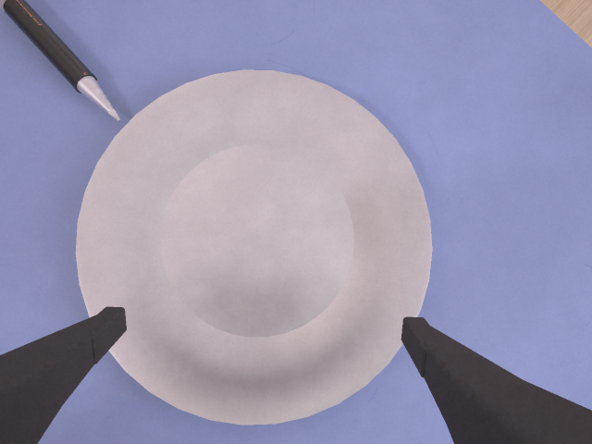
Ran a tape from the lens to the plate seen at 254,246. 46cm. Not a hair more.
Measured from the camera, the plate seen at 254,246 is 46cm away.
